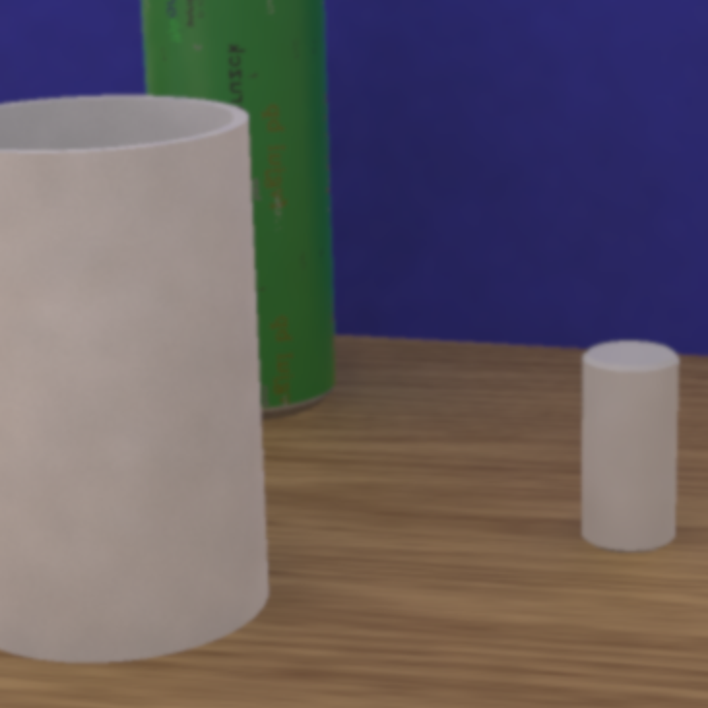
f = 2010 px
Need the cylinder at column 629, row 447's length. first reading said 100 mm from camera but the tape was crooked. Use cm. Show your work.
Depth ≈ 49.1 cm
Edges: (630, 342), (630, 551)
Size in the image = 551 - 342 = 209 px
Actual size = depth * size in the image / focal length = 49.1 * 209 / 2010 = 5.1 cm
